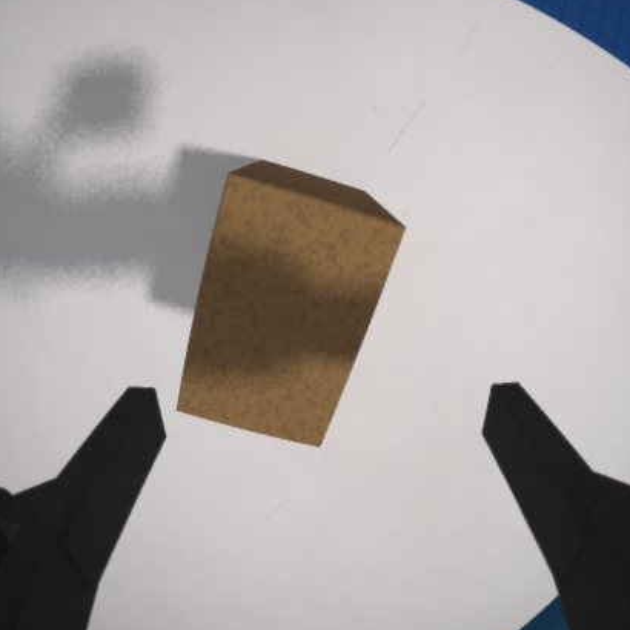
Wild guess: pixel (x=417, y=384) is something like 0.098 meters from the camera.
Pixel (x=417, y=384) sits 0.257 meters from the camera.
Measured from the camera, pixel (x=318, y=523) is 0.307 meters away.
